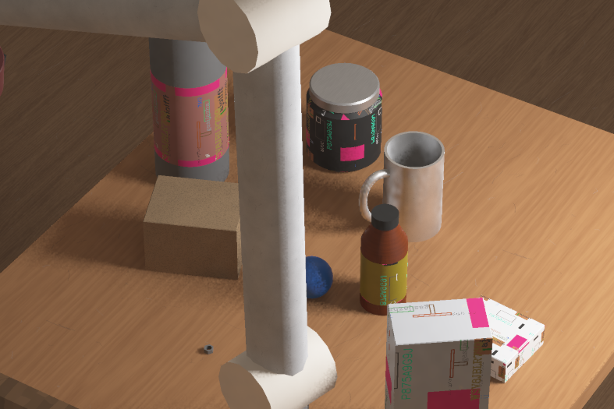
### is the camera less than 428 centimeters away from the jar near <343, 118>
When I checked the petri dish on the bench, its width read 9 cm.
Yes.

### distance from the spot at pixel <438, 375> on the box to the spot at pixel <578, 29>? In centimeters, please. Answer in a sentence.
Taking depth into account, the spot at pixel <438, 375> on the box and the spot at pixel <578, 29> are 196 centimeters apart.

